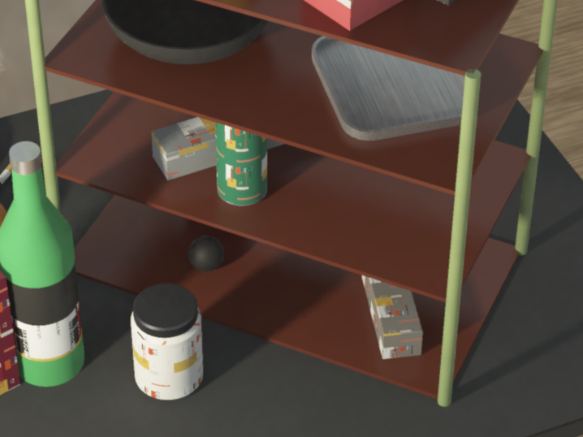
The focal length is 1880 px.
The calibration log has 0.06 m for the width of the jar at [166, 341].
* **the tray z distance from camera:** 1.6 m
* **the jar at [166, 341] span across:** 0.06 m
